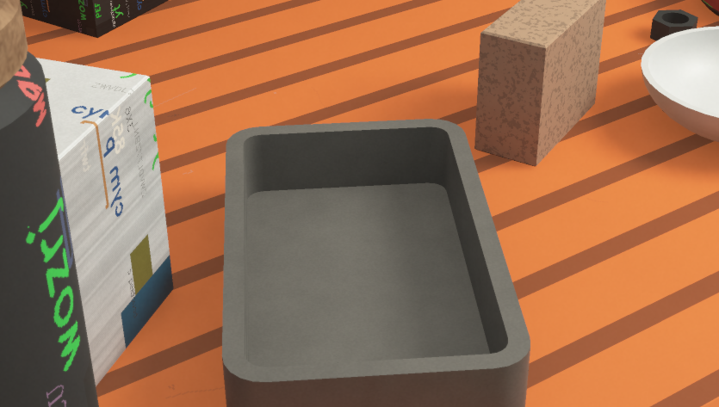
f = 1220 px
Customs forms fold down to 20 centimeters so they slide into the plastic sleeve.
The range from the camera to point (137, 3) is 60.8 centimeters.
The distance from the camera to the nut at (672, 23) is 57.7 centimeters.
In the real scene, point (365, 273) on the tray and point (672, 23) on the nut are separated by 23.9 centimeters, point to point.
